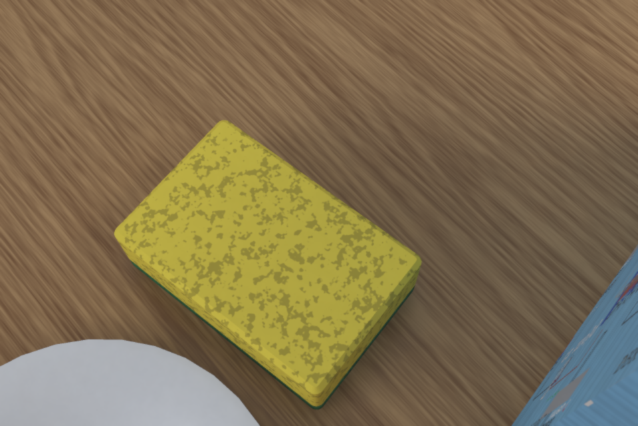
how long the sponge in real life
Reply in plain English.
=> I'd put the sponge at 10 cm.
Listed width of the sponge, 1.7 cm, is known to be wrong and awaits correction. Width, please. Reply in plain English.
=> About 6.7 cm across.
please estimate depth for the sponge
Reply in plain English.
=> Somewhere near 29.3 cm.
